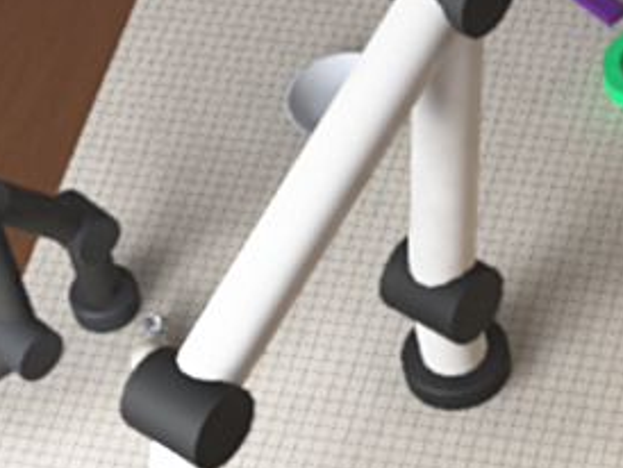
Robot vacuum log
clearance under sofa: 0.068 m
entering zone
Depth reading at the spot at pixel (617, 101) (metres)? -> 3.6
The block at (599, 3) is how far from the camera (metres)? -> 3.7
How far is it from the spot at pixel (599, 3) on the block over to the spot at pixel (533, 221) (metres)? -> 0.3
